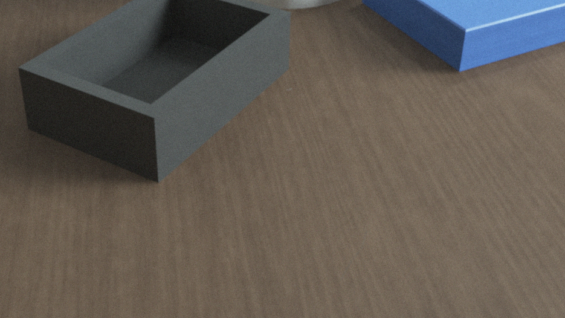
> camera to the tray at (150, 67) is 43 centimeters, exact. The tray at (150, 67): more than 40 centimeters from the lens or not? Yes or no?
yes
